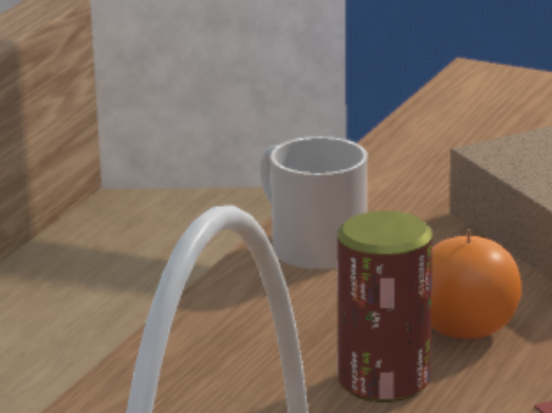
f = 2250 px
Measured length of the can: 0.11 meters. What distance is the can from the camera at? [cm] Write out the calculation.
Physical span ≈ 11.0 cm (from the question)
Edges: (384, 210), (384, 401)
Apparent span = 401 - 210 = 191 px
Depth = focal length · physical span / apparent span = 2250 · 11.0 / 191 = 129.6 cm
